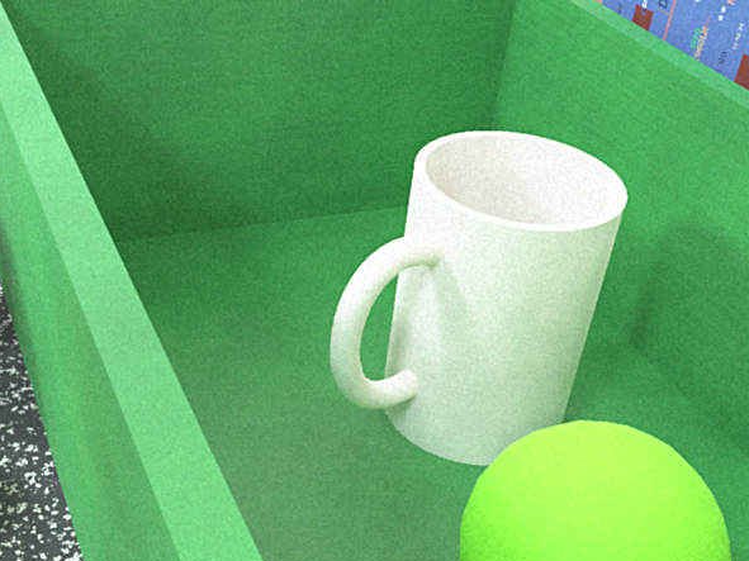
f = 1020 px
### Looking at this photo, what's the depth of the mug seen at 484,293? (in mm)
I'd say 329 mm.

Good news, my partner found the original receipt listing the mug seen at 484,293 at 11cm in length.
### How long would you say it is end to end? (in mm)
It's 110 mm, as stated.

